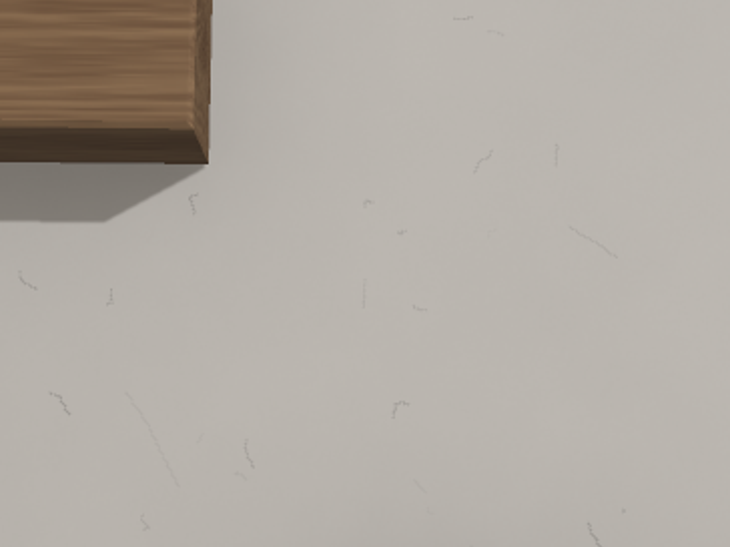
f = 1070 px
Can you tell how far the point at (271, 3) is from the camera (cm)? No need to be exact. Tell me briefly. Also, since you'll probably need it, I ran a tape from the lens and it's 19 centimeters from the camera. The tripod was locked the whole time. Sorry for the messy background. 19 centimeters.
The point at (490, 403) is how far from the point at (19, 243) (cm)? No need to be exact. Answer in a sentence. It comes to 8 centimeters.
